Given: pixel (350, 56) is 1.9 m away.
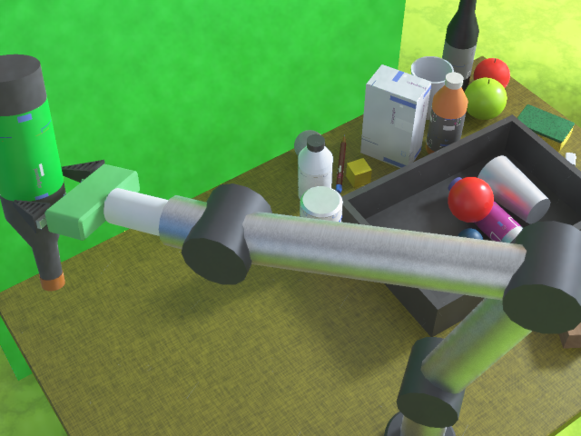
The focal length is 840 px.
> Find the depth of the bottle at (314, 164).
1.39 m
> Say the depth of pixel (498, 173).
1.41 m
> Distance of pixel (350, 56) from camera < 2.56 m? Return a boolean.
true
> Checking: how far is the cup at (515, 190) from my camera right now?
1.39 m
